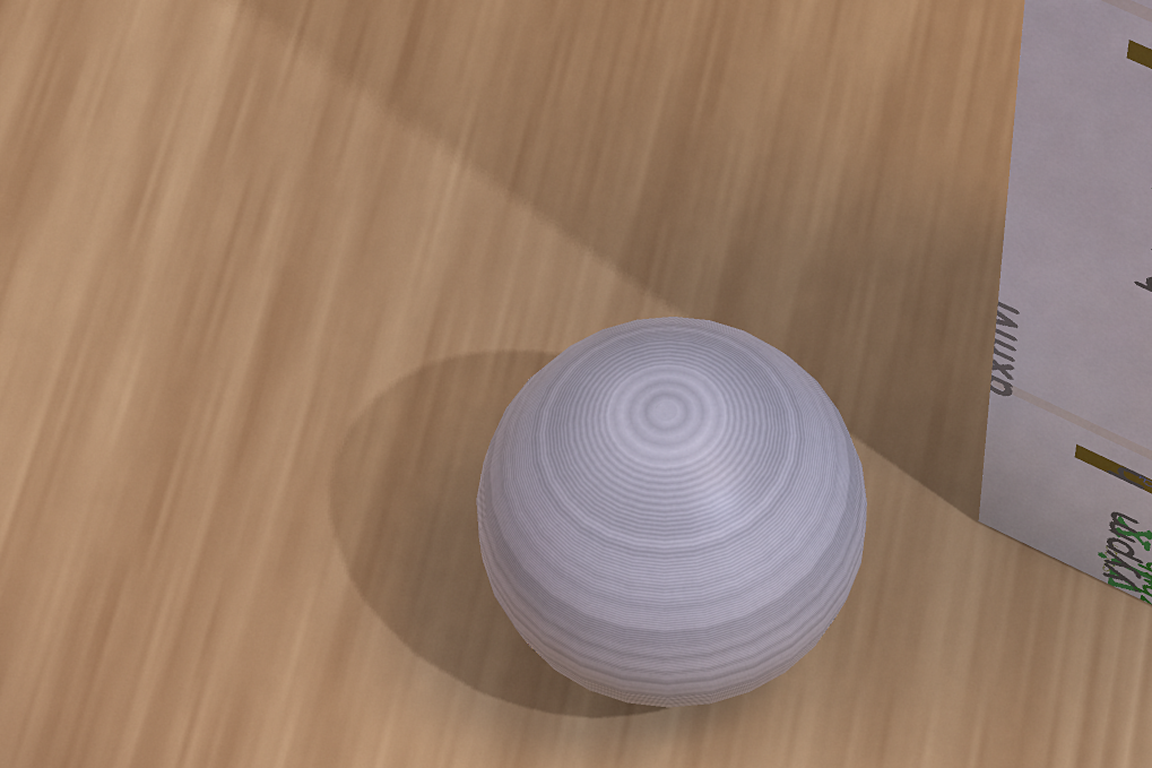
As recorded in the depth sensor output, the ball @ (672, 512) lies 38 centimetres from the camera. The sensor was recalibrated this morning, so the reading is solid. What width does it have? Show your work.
Depth: about 38.0 cm, as given
Edge pixels: (478, 529), (865, 494)
Apparent size = sqrt((865 - 478)^2 + (529 - 494)^2) = 389 px
Focal length: about 3700 px
Physical size = depth * apparent size / focal length = 38.0 * 389 / 3700 = 4.0 cm
